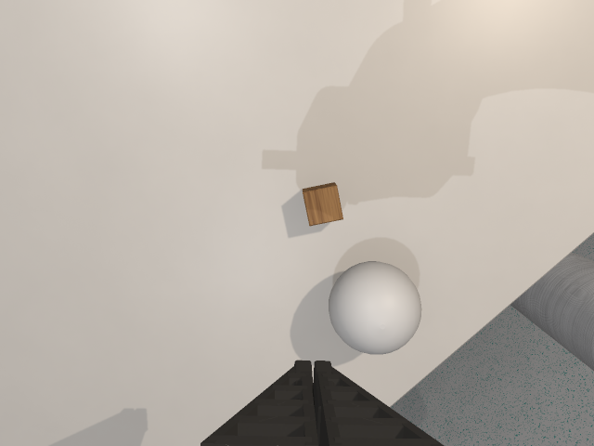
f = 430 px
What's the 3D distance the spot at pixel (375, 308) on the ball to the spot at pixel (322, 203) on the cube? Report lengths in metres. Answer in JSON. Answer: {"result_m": 0.081}
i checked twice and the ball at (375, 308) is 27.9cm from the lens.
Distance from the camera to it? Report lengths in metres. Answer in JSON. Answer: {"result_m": 0.279}
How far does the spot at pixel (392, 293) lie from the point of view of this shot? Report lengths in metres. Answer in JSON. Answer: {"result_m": 0.282}
